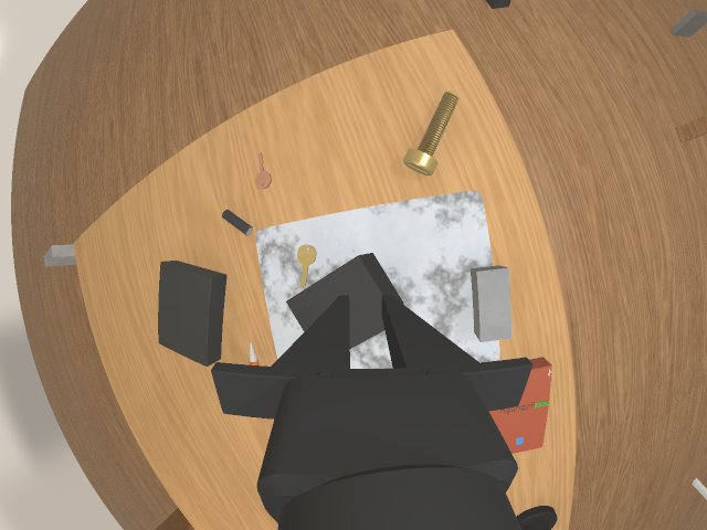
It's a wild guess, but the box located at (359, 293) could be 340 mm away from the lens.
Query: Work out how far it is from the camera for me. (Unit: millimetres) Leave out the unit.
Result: 274
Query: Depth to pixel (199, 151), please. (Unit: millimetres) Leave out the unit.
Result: 409
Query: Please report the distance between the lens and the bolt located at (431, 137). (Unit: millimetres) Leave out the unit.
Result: 313
